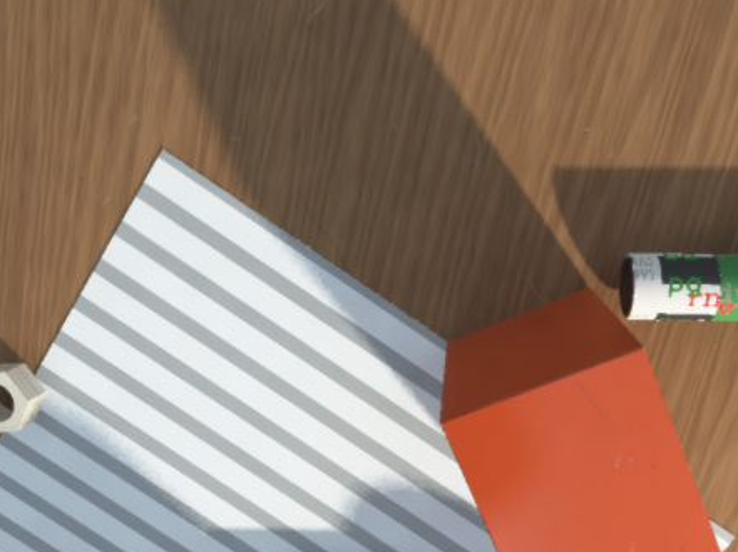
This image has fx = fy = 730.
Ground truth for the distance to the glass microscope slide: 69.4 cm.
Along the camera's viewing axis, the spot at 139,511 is 24.1 cm out.
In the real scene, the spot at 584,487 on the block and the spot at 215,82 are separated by 14.8 cm, point to point.
